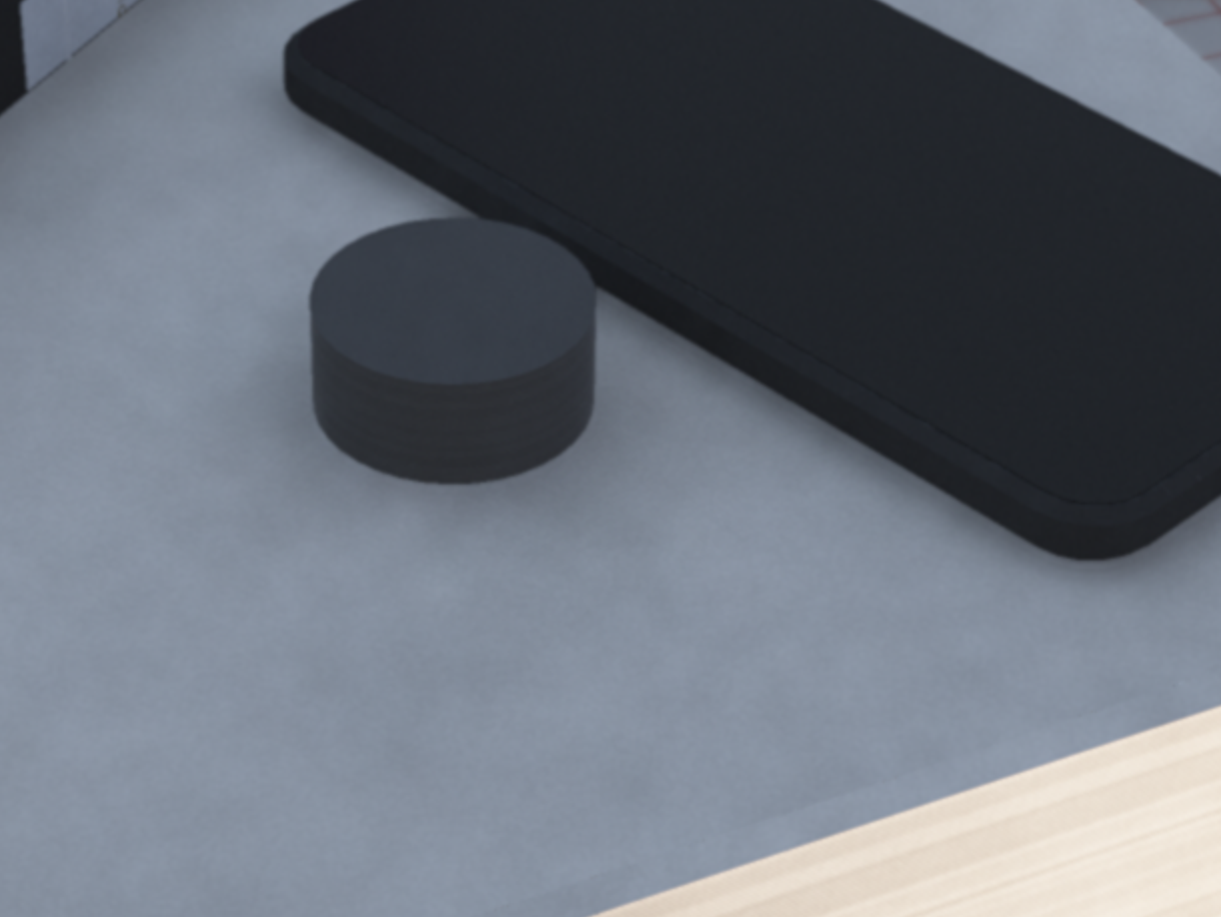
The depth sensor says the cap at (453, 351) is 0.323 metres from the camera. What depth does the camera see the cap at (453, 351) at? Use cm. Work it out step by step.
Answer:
Depth: about 32.3 cm (as stated)
So the depth is 32.3 cm.
